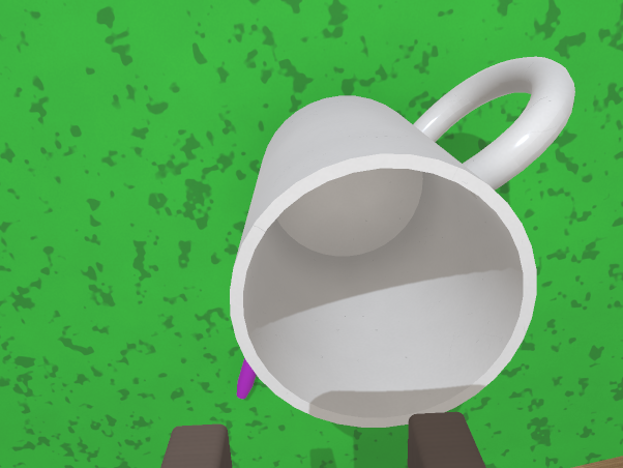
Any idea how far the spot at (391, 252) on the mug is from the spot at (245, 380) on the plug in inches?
about 3.6 in

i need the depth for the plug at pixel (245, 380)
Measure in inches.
about 9.5 in

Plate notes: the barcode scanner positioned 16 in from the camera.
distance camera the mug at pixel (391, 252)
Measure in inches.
about 8.4 in

